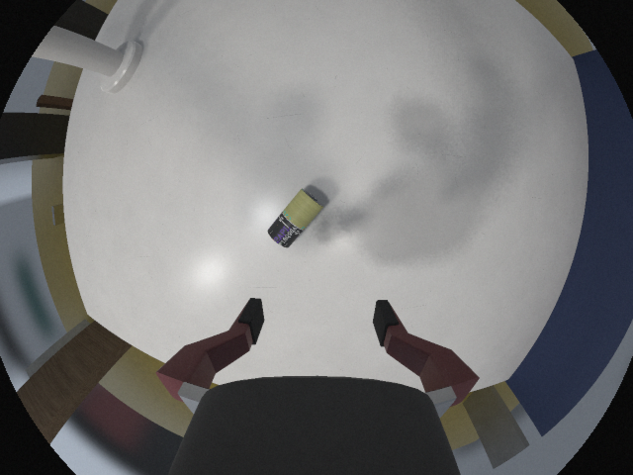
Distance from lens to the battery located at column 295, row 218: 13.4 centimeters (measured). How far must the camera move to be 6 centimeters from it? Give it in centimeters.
7.4 centimeters
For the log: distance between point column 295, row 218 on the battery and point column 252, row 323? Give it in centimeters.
8 centimeters
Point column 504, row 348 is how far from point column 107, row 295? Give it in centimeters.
59.9 centimeters
